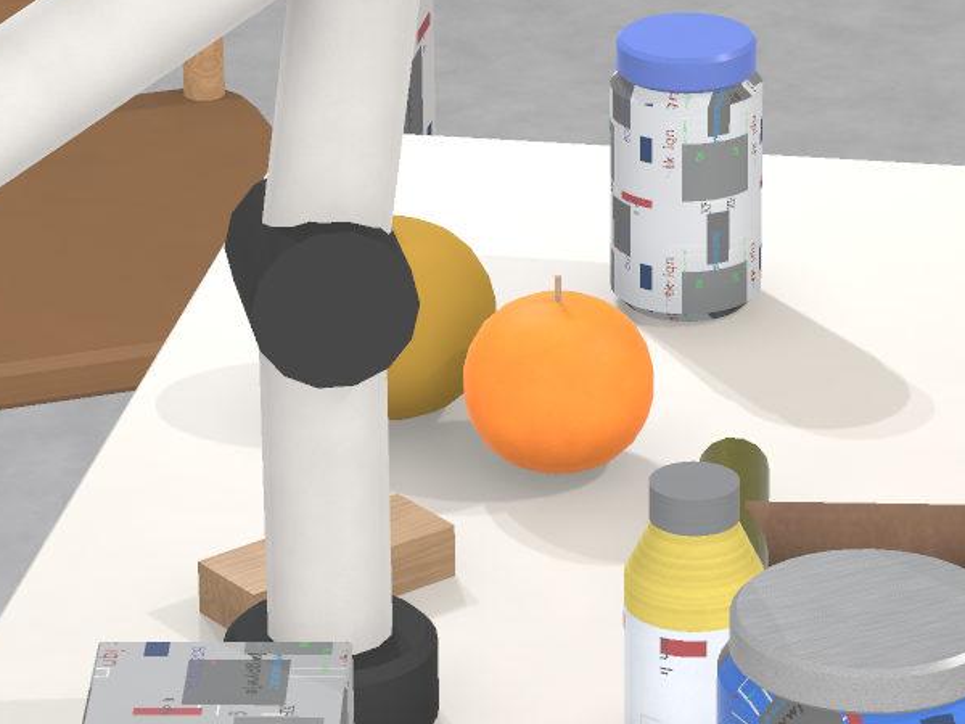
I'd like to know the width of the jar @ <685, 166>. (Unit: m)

0.06 metres.

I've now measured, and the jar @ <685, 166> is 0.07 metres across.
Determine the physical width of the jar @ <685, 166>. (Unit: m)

0.07 metres.

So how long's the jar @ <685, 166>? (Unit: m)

0.14 metres.

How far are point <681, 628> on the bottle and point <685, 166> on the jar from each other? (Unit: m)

0.46 metres.

